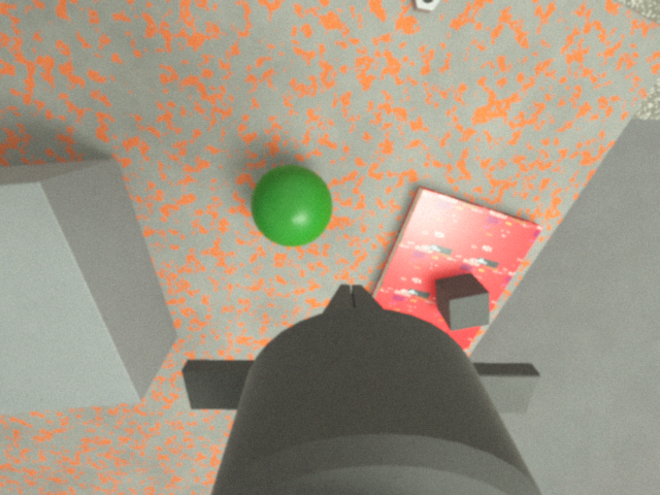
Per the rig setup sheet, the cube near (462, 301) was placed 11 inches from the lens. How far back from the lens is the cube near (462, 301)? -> 11 inches
